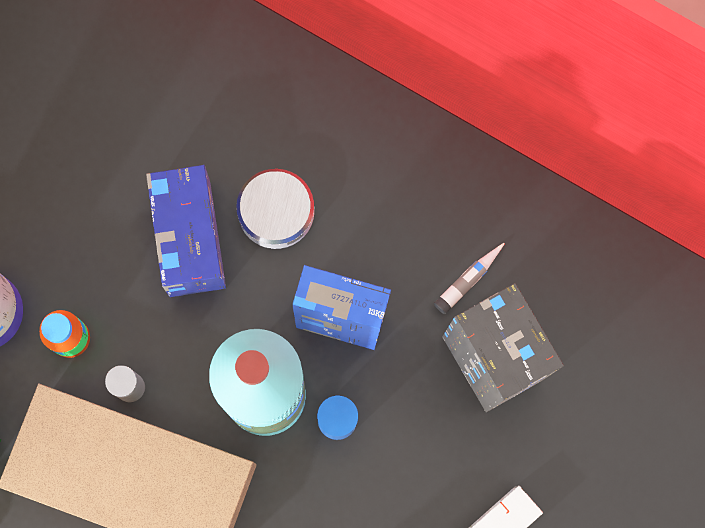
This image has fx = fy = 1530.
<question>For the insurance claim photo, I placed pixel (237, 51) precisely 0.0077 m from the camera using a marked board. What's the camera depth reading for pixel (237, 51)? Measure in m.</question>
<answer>That 0.0077 m doesn't fit this picture. I'd estimate 1.74 m.</answer>
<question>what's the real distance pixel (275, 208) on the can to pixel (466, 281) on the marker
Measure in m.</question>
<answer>about 0.22 m</answer>
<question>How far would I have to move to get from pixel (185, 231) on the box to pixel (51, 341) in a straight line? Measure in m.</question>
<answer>about 0.18 m</answer>
